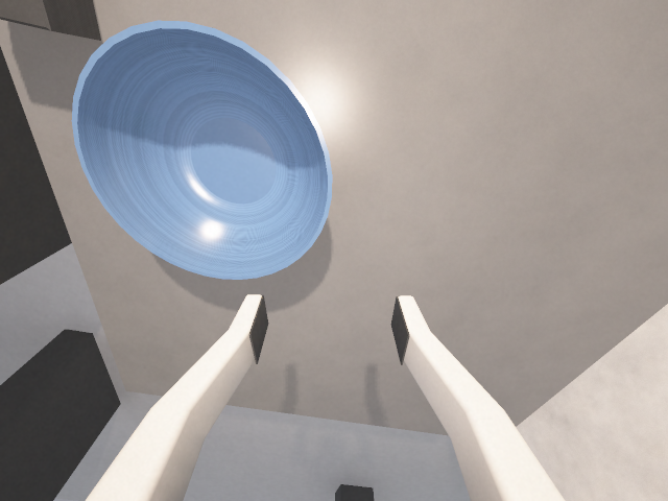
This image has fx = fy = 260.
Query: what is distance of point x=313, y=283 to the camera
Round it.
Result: The camera depth at point x=313, y=283 is 28 cm.
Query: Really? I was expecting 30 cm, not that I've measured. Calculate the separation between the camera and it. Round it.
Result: The camera depth at point x=313, y=283 is 28 cm.
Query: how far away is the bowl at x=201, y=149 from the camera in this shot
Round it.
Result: The range from the camera to the bowl at x=201, y=149 is 21 cm.
